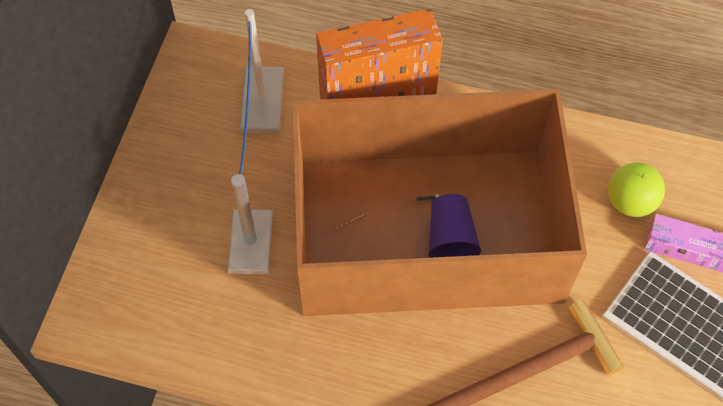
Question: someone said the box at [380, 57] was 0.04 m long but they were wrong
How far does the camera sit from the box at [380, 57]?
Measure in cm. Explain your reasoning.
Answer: True size ≈ 17.6 cm
Edges: (317, 58), (441, 51)
Size in pixels = √((441 - 317)² + (58 - 51)²) = 124 px
Focal length ≈ 1060 px
Depth = focal length · true size / size in pixels = 1060 · 17.6 / 124 = 150.5 cm
